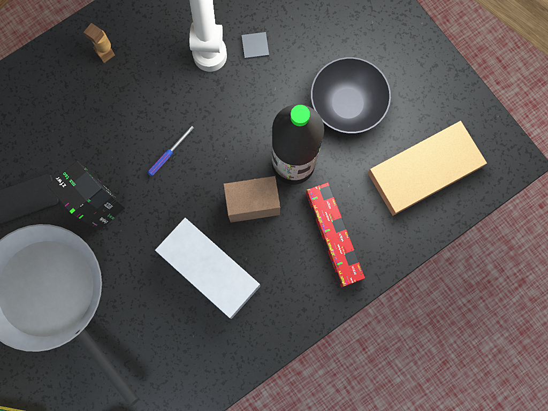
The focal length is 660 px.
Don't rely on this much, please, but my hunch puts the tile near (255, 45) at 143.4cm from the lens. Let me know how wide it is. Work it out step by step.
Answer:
Depth ≈ 138.0 cm
Edge pixels: (243, 47), (267, 44)
Span in pixels = sqrt((267 - 243)^2 + (47 - 44)^2) = 24 px
True span = depth * span in pixels / focal length = 138.0 * 24 / 660 = 5.0 cm
